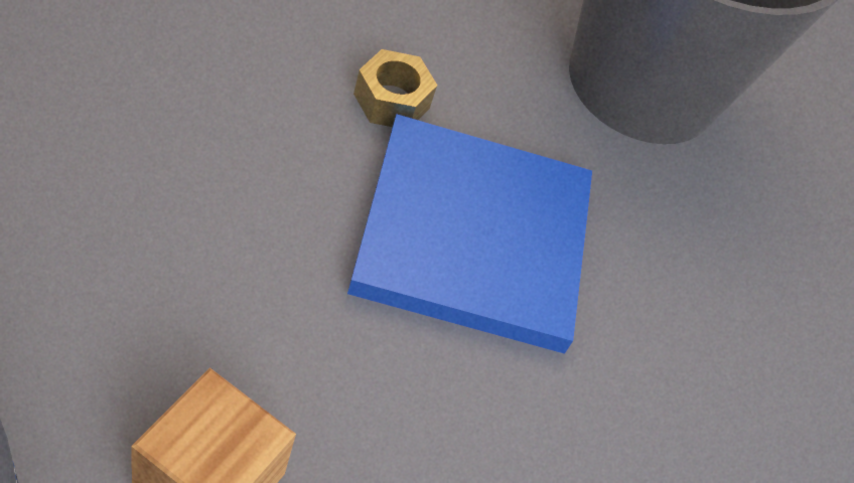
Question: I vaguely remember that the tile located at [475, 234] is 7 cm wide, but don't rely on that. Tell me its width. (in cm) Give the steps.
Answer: Depth: about 37.0 cm
Edge pixels: (372, 204), (581, 261)
Apparent size = sqrt((581 - 372)^2 + (261 - 204)^2) = 217 px
Focal length: about 1070 px
Physical size = depth * apparent size / focal length = 37.0 * 217 / 1070 = 7.5 cm
